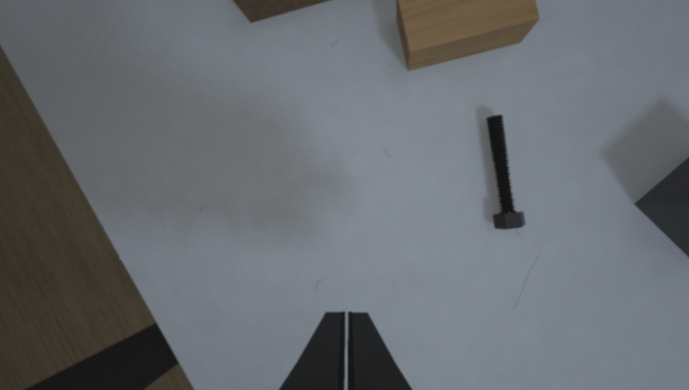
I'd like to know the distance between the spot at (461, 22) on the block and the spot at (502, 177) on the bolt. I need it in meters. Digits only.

0.074

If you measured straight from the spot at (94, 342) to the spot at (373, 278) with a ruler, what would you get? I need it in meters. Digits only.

1.307

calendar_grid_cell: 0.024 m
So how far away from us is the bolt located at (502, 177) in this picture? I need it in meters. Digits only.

0.173

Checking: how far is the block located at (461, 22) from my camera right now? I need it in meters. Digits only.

0.162

